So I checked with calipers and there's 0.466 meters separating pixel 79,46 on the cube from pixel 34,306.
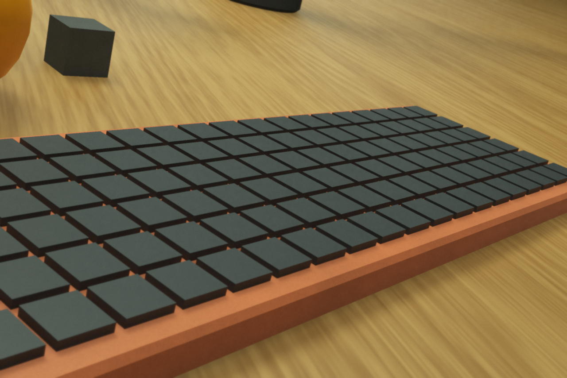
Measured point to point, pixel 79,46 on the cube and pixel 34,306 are 0.466 meters apart.
